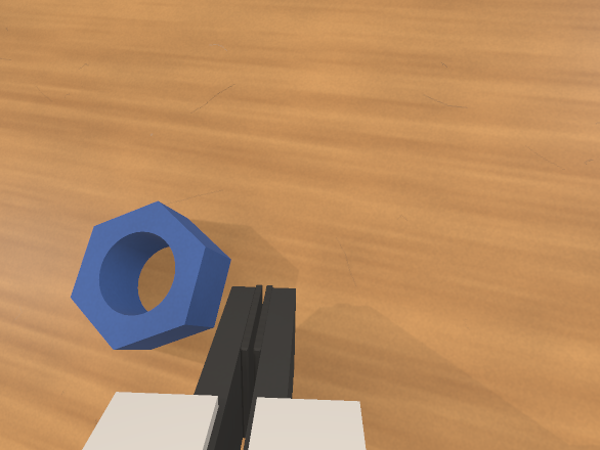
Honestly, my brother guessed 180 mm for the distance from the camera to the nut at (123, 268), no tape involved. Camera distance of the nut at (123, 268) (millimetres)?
121 mm
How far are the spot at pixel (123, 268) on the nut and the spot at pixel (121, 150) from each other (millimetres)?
41 mm
